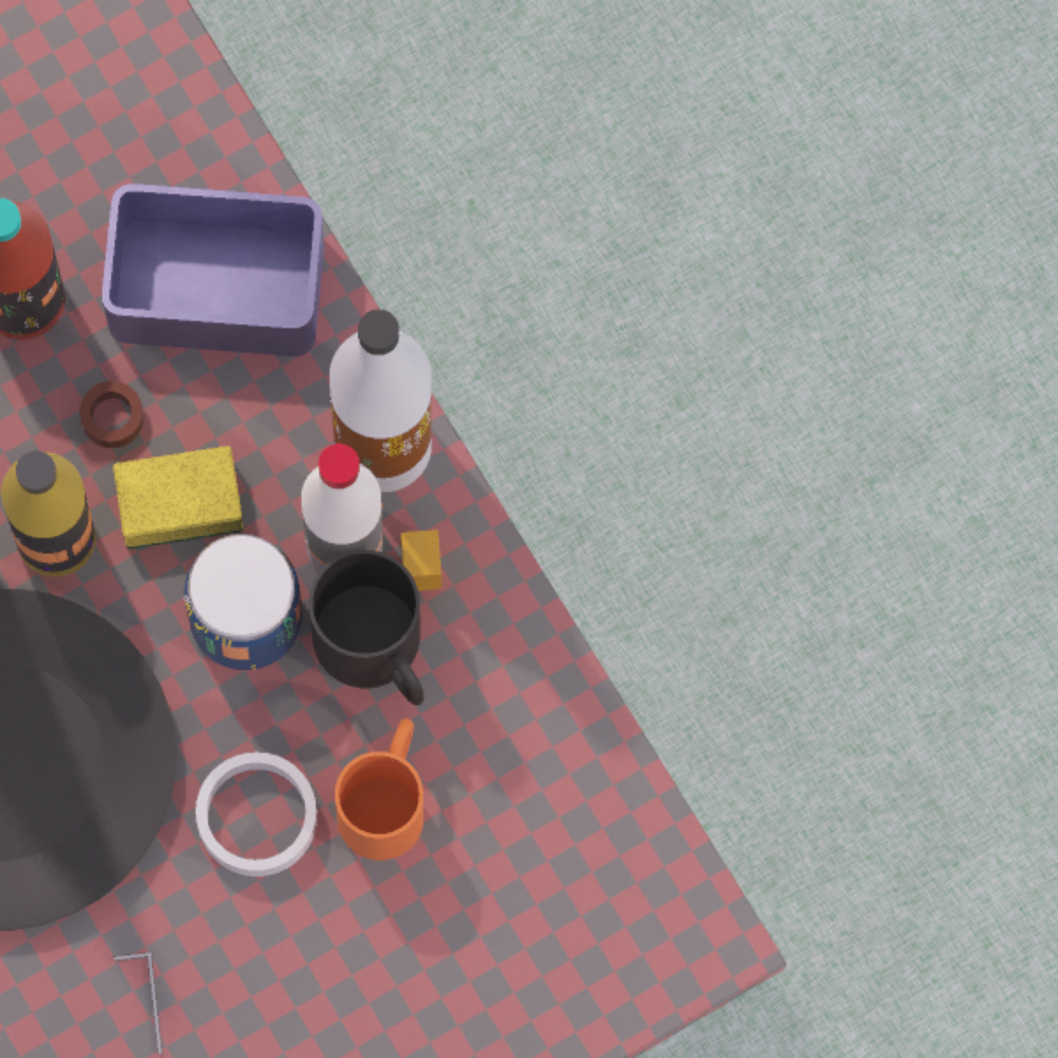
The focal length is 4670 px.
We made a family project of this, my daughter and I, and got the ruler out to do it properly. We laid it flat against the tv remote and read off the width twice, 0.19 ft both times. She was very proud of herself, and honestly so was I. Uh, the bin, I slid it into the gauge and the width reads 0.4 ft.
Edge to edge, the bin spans 0.4 ft.
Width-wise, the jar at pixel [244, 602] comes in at 0.2 ft.
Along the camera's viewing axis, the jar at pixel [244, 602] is 8.3 ft out.
